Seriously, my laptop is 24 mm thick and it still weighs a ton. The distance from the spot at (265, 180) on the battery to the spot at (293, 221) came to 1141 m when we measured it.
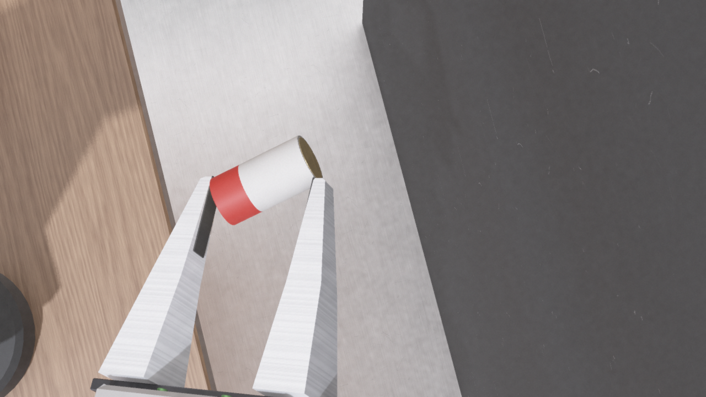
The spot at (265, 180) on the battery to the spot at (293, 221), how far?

That 1141 m doesn't fit this picture. I'd estimate 1141 mm.

